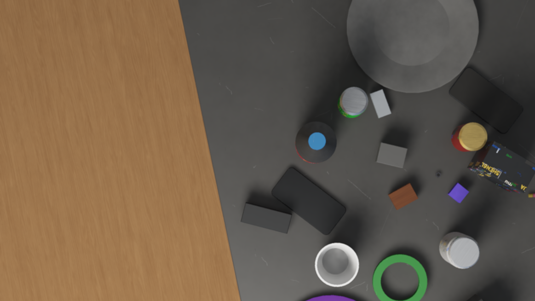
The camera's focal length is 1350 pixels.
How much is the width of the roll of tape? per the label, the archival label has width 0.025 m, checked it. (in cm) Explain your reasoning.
Depth ≈ 264.0 cm
Edge pixels: (380, 300), (418, 262)
Apparent size = √((418 − 380)² + (300 − 262)²) = 54 px
Actual size = depth × apparent size ÷ focal length = 264.0 × 54 ÷ 1350 = 10.6 cm
